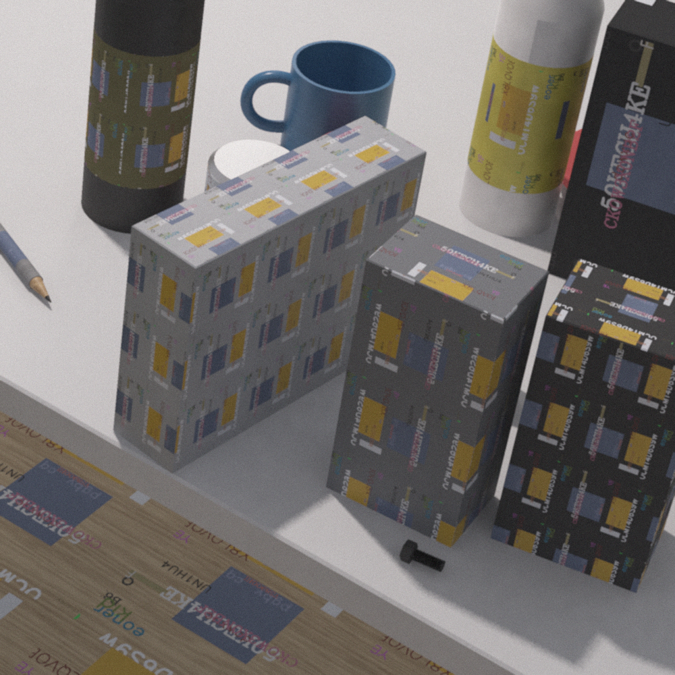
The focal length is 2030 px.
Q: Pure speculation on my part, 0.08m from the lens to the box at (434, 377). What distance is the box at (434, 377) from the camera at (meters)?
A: 1.21m.
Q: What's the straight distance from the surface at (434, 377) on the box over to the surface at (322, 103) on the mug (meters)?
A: 0.41m.
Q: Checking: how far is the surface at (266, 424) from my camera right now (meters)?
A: 1.34m.
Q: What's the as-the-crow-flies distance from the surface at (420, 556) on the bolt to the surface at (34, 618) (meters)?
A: 1.22m.
